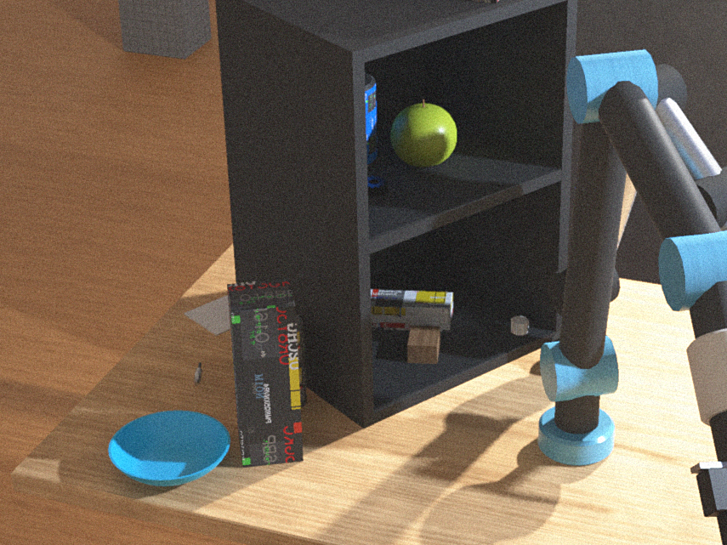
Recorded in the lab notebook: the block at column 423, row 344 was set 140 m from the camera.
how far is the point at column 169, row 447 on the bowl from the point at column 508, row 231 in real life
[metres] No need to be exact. 0.5 m.
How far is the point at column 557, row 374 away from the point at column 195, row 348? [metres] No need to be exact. 0.5 m.
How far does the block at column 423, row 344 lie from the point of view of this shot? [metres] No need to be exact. That 140 m doesn't fit this picture. I'd estimate 2.2 m.
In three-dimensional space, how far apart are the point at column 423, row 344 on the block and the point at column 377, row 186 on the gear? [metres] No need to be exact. 0.2 m.
